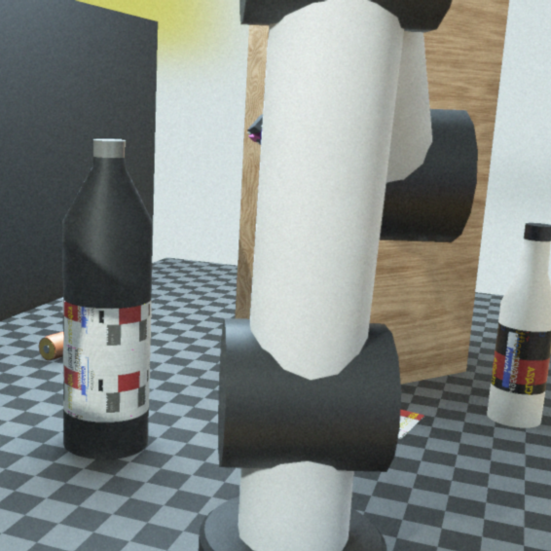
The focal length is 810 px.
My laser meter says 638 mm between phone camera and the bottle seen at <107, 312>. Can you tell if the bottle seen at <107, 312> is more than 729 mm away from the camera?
No
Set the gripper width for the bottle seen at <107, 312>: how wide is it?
71 mm
